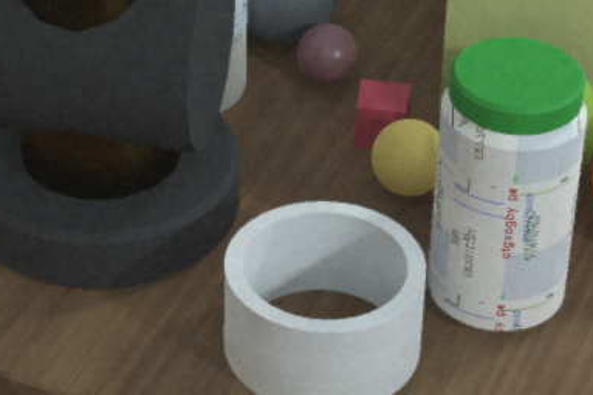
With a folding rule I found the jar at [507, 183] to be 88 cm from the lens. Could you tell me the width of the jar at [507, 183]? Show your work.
Depth = 88.0 cm (from the question)
Edge pixels: (435, 178), (576, 189)
Size in the image = sqrt((576 - 435)^2 + (189 - 178)^2) = 141 px
Focal length ≈ 1920 px
Physical size = depth * size in the image / focal length = 88.0 * 141 / 1920 = 6.5 cm
